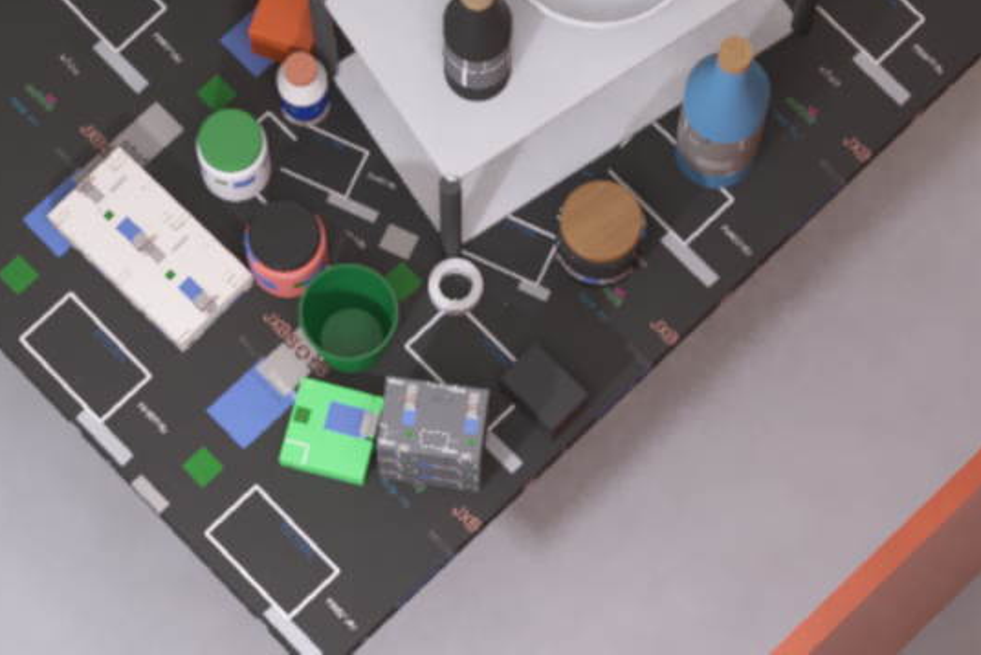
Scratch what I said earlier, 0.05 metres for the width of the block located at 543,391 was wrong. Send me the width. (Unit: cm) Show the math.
Distance: about 360.0 cm
Opposite edges: (513, 362), (572, 421)
Size in the image = sqrt((572 - 513)^2 + (421 - 362)^2) = 83 px
Focal length: about 3950 px
Physical size = distance * size in the image / focal length = 360.0 * 83 / 3950 = 7.6 cm
